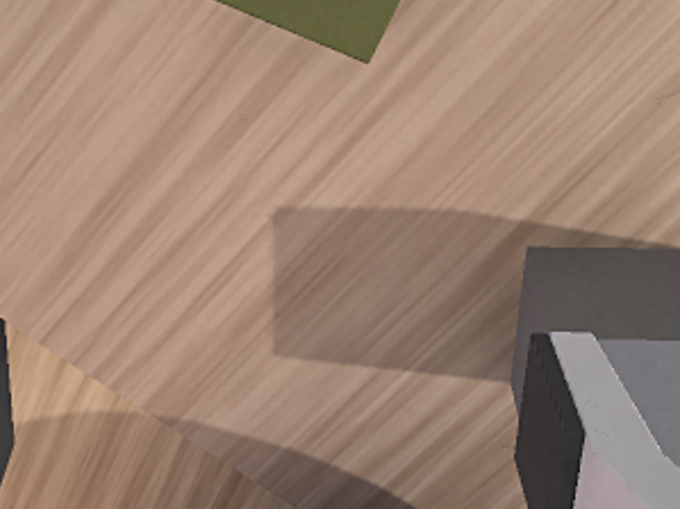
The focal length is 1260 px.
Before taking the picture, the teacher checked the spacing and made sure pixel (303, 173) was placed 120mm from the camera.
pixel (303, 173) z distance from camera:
120mm
